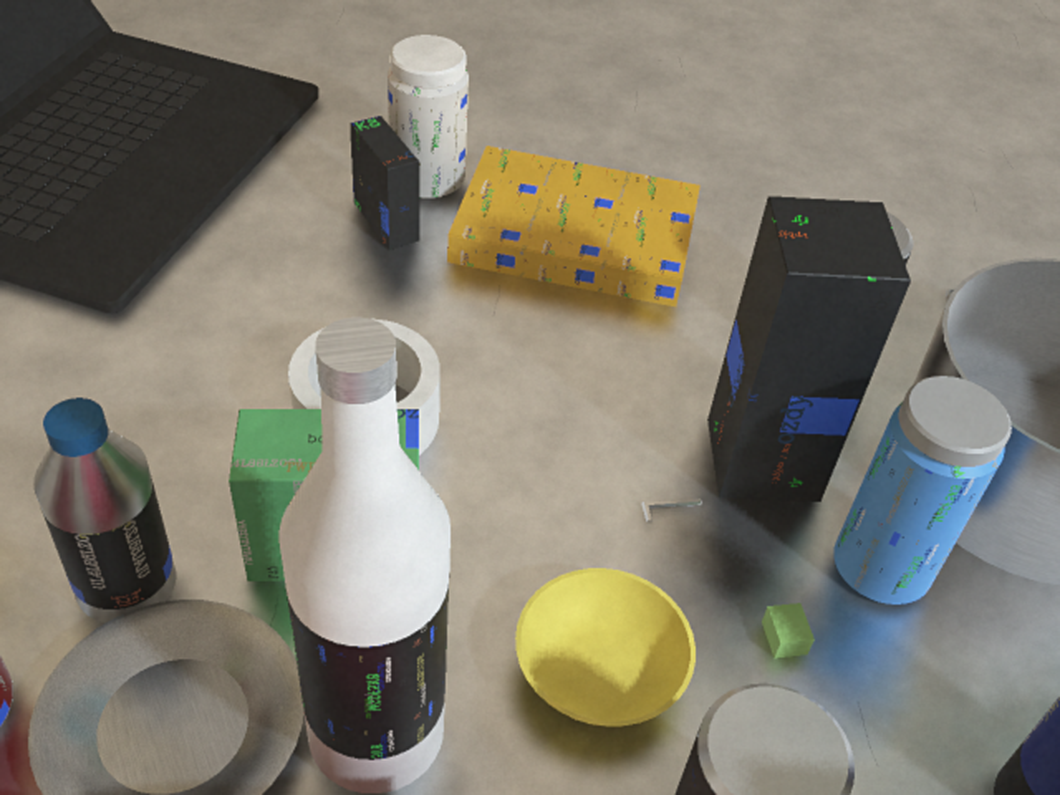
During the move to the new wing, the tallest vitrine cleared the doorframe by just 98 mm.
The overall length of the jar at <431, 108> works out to 132 mm.
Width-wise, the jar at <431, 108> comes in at 63 mm.
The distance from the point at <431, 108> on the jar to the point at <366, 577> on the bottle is 533 mm.
